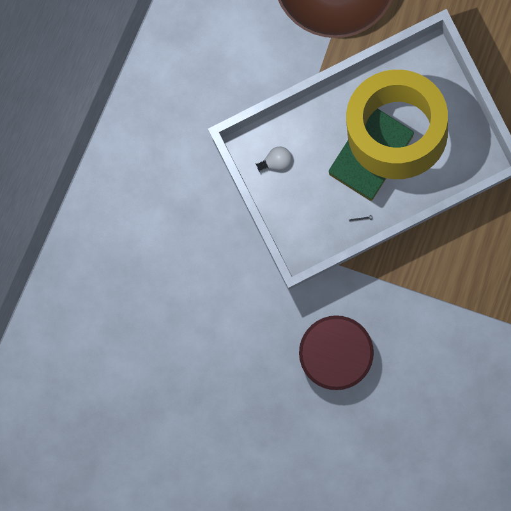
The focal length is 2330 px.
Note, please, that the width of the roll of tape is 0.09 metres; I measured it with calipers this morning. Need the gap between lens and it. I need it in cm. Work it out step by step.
Real size = 9.0 cm (as stated)
Endpoints: (346, 124), (447, 124)
Size in the image = 447 - 346 = 101 px
Depth = focal length * real size / size in the image = 2330 * 9.0 / 101 = 207.6 cm
